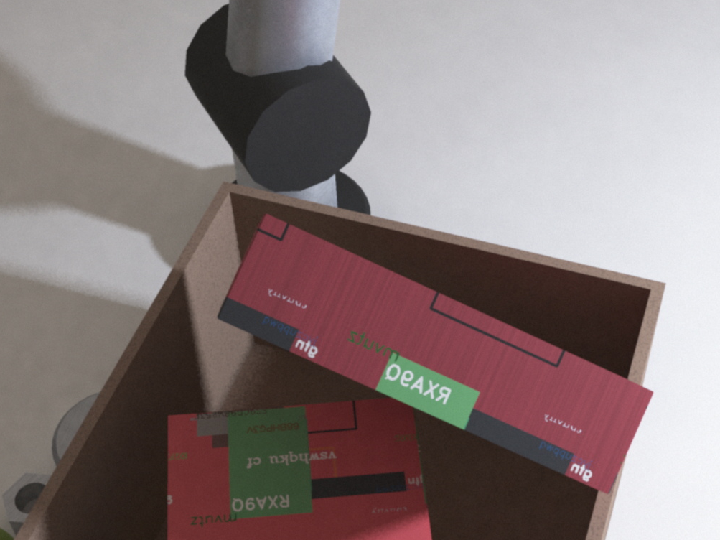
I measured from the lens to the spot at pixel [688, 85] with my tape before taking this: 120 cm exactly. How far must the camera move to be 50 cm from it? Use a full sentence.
That comes to 70 cm.

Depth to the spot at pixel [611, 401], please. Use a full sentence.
The spot at pixel [611, 401] sits 64.1 cm from the camera.

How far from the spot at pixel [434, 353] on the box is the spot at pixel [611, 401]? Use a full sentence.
The direct distance between the spot at pixel [434, 353] on the box and the spot at pixel [611, 401] works out to 9.5 cm.

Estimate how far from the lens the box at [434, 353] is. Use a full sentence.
The camera depth at the box at [434, 353] is 63.2 cm.

